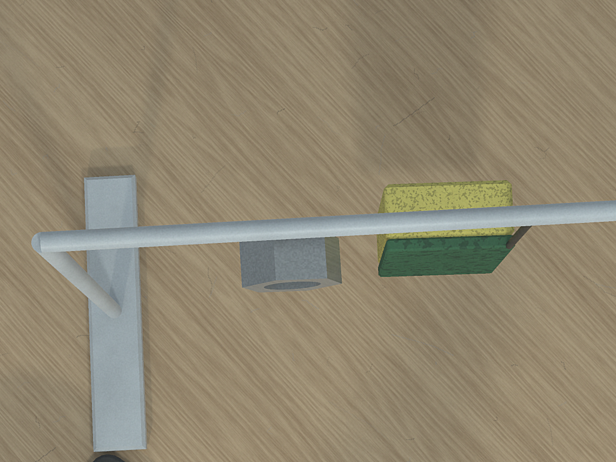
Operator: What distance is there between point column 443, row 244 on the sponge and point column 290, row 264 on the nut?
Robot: 10.3 centimetres.
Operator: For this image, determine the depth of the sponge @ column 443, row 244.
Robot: 73 centimetres.
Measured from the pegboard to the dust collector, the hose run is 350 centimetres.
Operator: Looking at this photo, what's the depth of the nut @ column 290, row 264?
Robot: 65.5 centimetres.
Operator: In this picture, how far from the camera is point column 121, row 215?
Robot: 90.9 centimetres.
